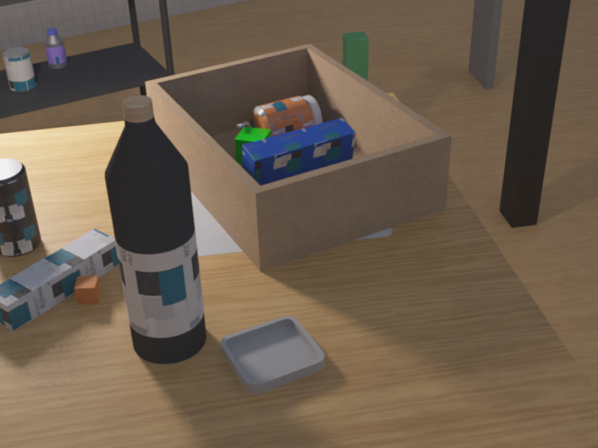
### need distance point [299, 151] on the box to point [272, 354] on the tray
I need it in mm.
343 millimetres

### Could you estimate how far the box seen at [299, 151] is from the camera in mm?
1230 millimetres

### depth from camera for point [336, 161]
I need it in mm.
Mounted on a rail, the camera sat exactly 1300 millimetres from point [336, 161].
1300 millimetres

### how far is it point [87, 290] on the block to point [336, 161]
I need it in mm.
423 millimetres

